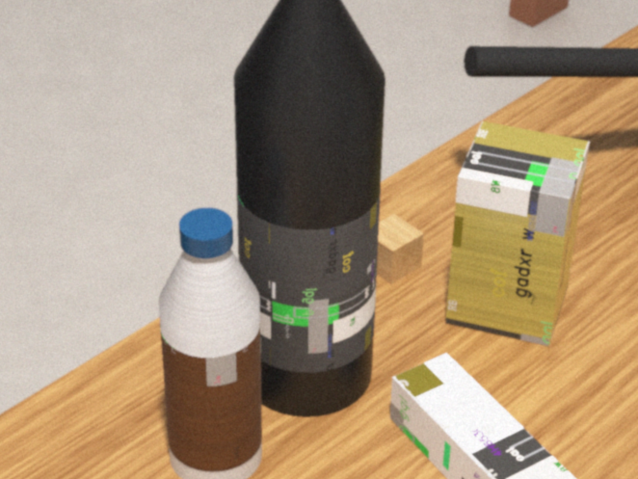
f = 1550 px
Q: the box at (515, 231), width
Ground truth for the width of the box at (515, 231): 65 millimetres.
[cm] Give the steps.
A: Physical span ≈ 6.5 cm (from the question)
There's nothing to calculate: the width is 6.5 cm.
